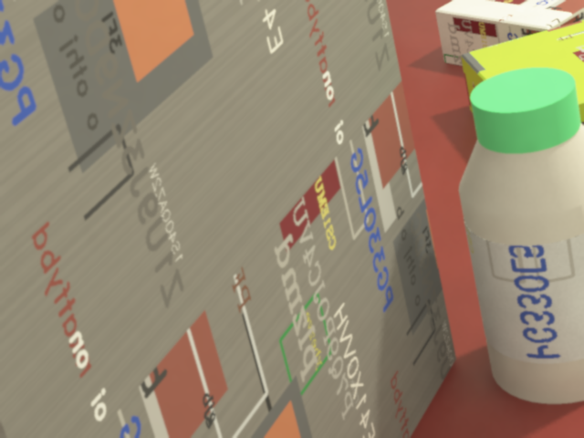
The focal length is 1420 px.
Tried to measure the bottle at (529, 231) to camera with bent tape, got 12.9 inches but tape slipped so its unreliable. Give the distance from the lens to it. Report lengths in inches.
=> 15.9
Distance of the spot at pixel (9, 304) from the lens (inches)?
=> 10.5
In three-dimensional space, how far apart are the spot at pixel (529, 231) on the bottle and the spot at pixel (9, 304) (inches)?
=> 7.3
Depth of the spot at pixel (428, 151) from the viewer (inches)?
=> 23.8
